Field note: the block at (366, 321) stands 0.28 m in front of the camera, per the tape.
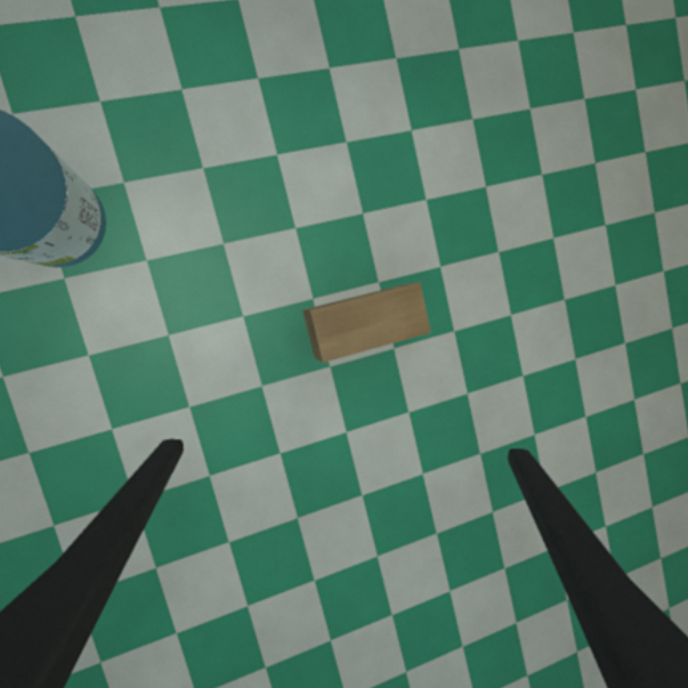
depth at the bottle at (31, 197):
0.17 m
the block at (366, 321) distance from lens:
0.28 m
